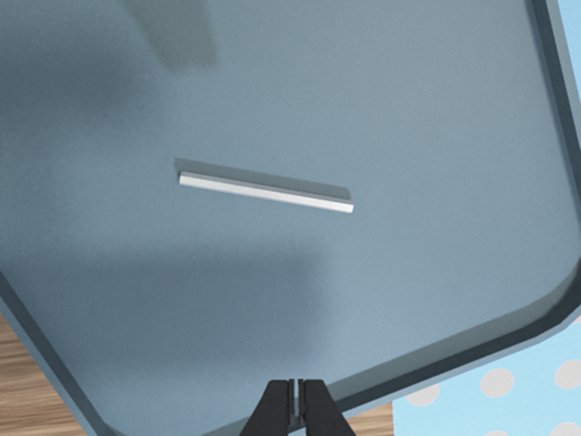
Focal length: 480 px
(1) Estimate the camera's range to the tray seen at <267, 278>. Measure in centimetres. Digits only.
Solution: 20
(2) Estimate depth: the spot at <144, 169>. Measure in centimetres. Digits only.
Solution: 18.4
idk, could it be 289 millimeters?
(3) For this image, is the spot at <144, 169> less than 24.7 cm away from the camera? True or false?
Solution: True.
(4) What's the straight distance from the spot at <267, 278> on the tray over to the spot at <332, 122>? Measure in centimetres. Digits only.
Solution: 7
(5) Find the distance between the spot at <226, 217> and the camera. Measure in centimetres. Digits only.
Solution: 19.1
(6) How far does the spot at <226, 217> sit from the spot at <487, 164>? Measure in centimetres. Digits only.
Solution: 10.6
